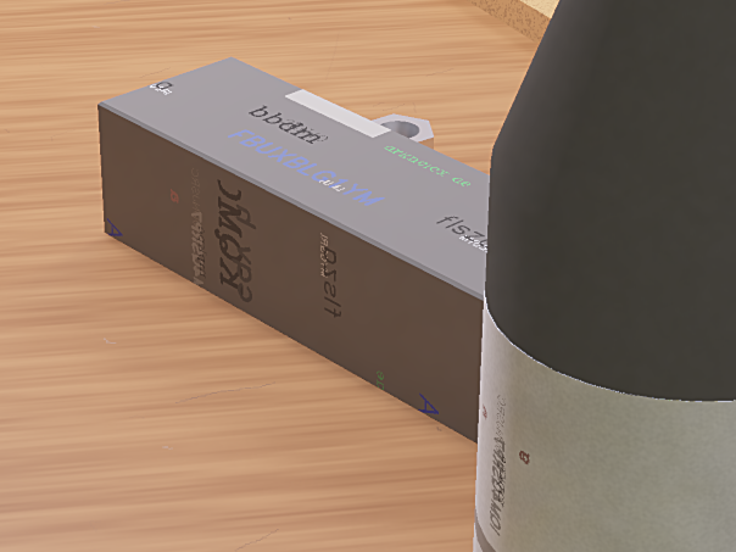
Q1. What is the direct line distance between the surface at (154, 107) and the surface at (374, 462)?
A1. 12.8 cm.

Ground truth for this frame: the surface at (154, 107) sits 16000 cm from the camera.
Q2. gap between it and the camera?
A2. I think there's been a mix-up: it looks like 59.1 cm, not 16000 cm.

